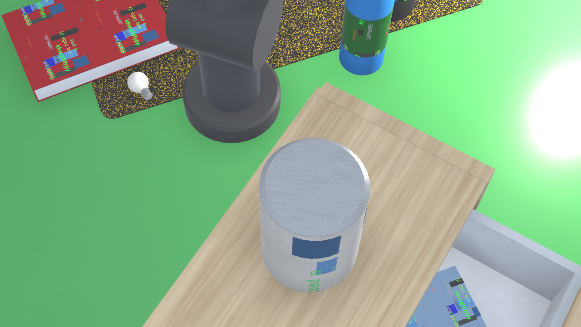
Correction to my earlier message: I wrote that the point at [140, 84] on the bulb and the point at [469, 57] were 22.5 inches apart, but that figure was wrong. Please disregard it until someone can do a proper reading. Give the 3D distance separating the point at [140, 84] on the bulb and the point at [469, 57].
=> 17.4 inches or so.
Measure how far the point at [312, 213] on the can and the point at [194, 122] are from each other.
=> approx 21.1 inches
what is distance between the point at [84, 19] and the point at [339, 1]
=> Estimated: 13.8 inches.
